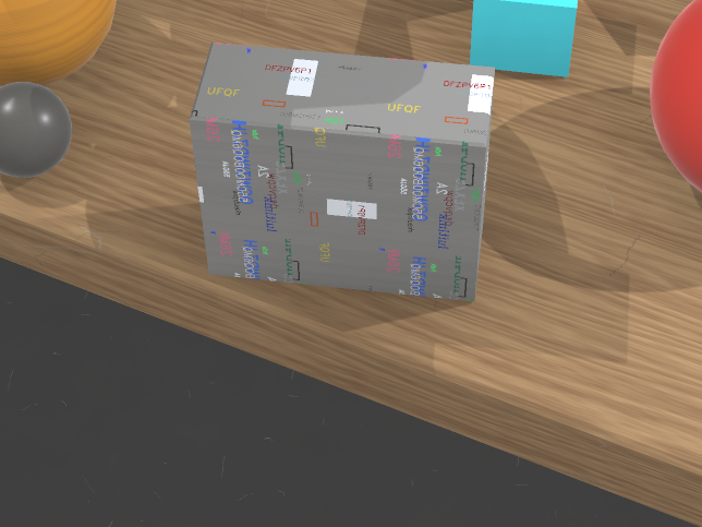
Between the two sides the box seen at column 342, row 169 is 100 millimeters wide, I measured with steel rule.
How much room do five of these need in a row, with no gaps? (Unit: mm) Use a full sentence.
That comes to 500 millimeters.
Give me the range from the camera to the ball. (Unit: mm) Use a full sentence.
The distance from the camera to the ball is 601 millimeters.
